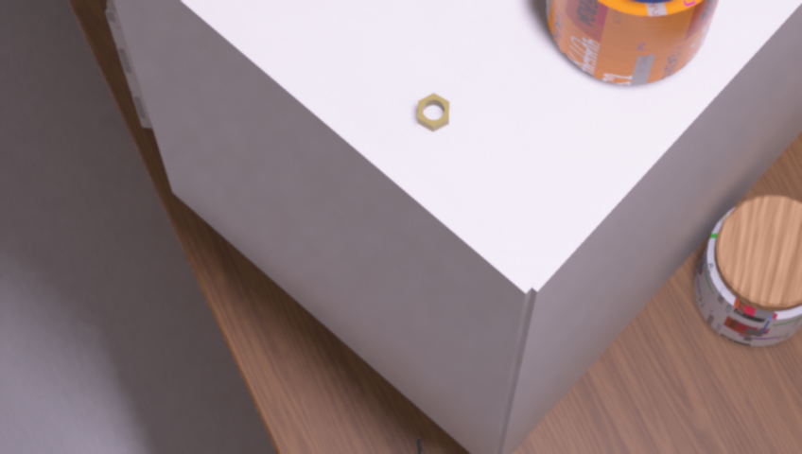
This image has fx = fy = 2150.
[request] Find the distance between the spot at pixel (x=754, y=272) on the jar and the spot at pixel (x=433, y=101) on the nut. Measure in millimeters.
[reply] 408mm
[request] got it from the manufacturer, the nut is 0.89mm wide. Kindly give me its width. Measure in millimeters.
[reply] It looks closer to 16mm, so I'd double-check that 0.89mm.
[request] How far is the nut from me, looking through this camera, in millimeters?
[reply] 1094mm
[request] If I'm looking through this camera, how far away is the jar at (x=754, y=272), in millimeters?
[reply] 1426mm
